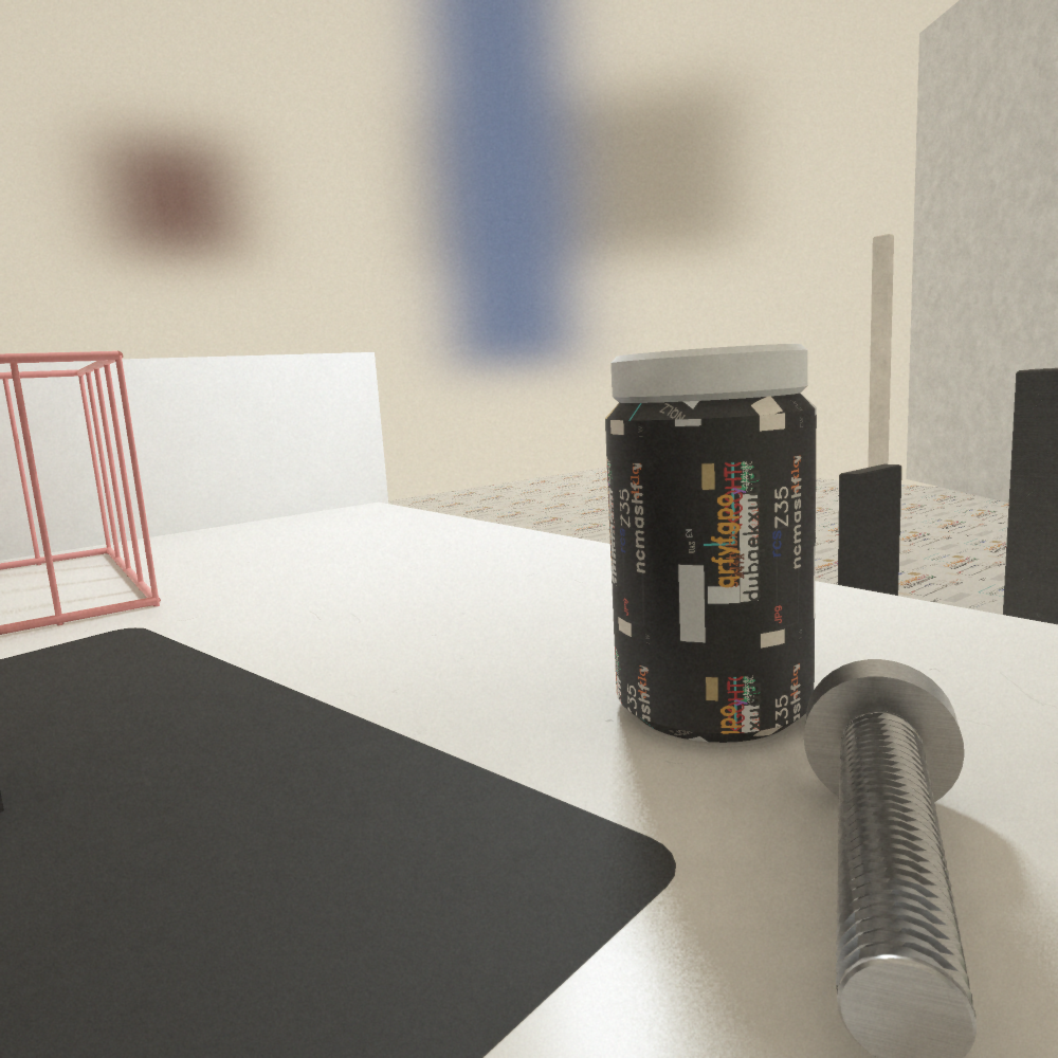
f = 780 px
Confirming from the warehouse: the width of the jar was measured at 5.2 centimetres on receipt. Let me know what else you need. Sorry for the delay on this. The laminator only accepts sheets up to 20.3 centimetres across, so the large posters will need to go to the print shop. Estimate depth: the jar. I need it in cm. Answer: 18.8 centimetres
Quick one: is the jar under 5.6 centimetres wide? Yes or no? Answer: Yes
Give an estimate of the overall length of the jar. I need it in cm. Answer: 9.9 centimetres
